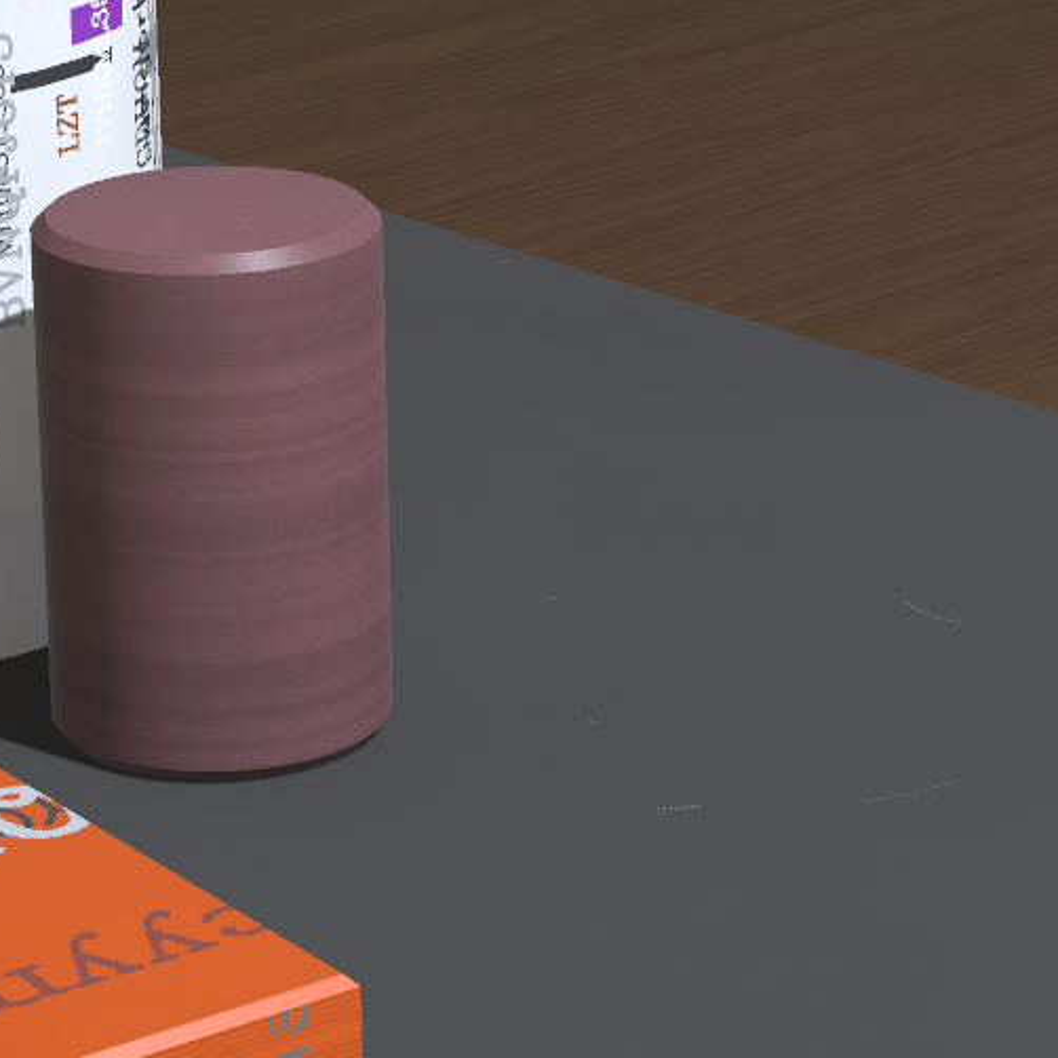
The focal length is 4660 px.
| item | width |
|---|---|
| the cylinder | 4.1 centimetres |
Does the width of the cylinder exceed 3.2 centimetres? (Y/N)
Y

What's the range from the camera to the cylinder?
The camera is 54.1 centimetres from the cylinder.

